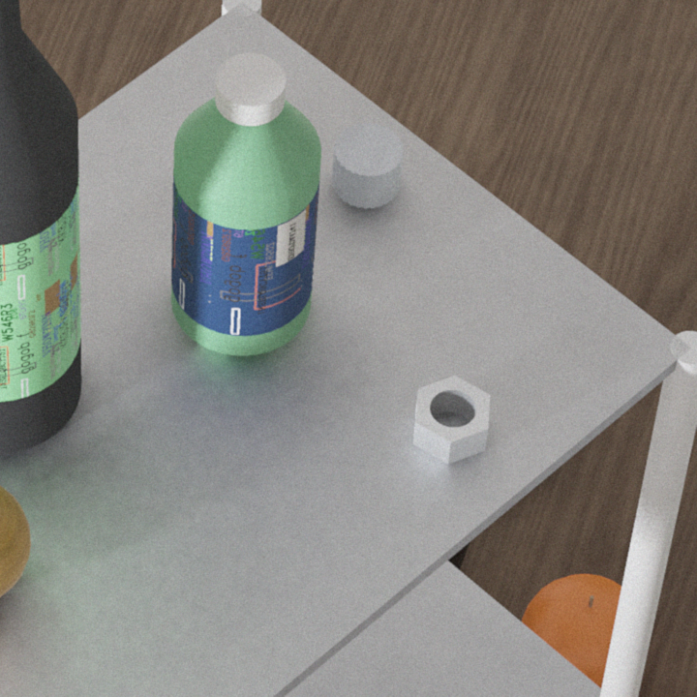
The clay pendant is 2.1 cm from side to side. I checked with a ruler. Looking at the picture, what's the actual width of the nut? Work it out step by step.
Distance from the camera ≈ 165.3 cm
Edge pixels: (415, 416), (488, 422)
Size in the image = √((488 - 415)² + (422 - 416)²) = 73 px
Focal length ≈ 3730 px
Physical size = distance from the camera × size in the image / focal length = 165.3 × 73 / 3730 = 3.2 cm
